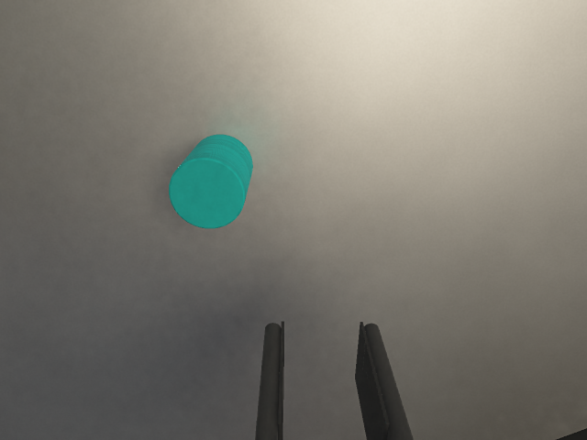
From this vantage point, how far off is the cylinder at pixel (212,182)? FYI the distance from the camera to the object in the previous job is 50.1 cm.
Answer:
12.6 cm
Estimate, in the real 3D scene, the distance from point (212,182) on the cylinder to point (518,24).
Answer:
11.9 cm
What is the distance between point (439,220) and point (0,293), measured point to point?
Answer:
19.8 cm
